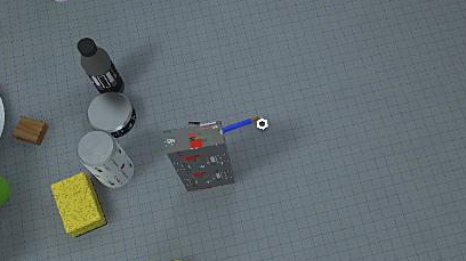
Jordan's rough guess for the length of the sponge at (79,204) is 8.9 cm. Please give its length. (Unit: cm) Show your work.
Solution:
Depth: about 95.5 cm
Endpoints: (68, 178), (88, 231)
Span in the image = sqrt((88 - 68)^2 + (231 - 178)^2) = 57 px
Focal length: about 550 px
True span = depth * span in the image / focal length = 95.5 * 57 / 550 = 9.9 cm
